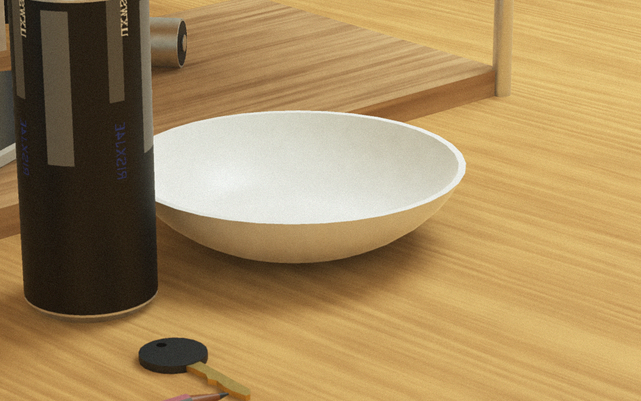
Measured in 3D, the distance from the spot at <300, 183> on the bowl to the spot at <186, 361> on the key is 18.7 cm.
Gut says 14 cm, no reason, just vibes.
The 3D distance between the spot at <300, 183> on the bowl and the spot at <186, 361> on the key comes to 18.7 cm.
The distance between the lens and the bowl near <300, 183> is 92.6 cm.
